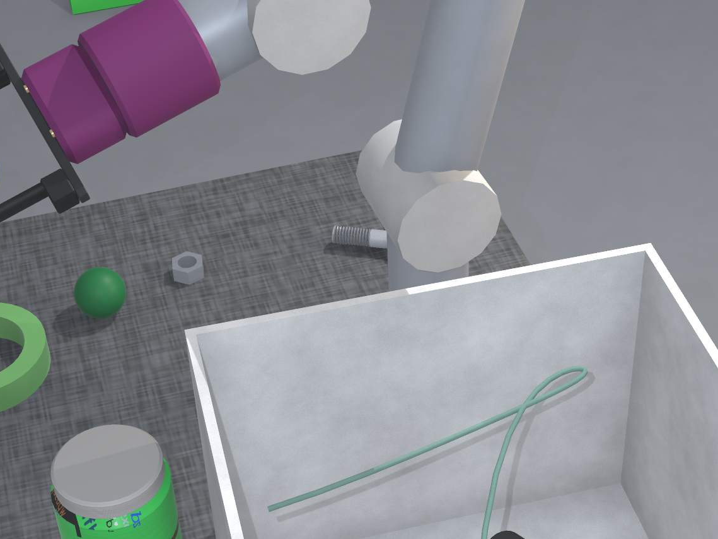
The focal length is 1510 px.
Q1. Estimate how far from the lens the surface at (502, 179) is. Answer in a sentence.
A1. The camera sees the surface at (502, 179) at a depth of 2469 mm.

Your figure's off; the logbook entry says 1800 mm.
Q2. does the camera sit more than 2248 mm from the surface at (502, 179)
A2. no

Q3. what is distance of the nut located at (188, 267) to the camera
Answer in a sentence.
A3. The nut located at (188, 267) sits 938 mm from the camera.

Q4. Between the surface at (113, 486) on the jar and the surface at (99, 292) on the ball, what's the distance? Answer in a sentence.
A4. The distance from the surface at (113, 486) on the jar to the surface at (99, 292) on the ball is 236 mm.

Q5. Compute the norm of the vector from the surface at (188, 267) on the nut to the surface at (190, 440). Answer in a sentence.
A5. Measured in 3D, the distance from the surface at (188, 267) on the nut to the surface at (190, 440) is 139 mm.

